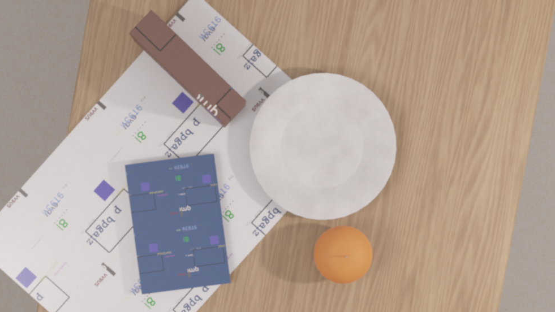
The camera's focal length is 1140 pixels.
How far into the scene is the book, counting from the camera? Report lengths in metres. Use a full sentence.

The z-distance from the camera to the book is 1.56 m.

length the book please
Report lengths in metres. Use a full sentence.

The true length of the book, not its pixel size, is 0.18 m.

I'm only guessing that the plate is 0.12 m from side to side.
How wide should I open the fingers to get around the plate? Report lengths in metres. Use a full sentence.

The width across the plate works out to 0.2 m.

